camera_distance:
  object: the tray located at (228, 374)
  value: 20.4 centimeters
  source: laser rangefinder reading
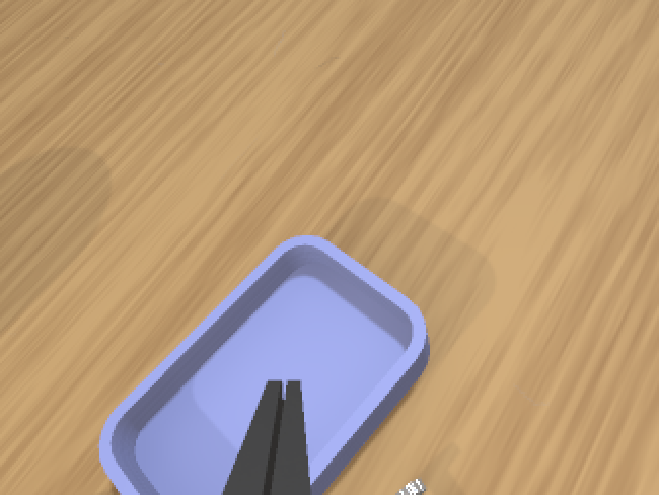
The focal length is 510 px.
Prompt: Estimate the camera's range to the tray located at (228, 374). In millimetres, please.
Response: 204 mm

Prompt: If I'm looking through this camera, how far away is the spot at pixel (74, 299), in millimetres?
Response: 247 mm

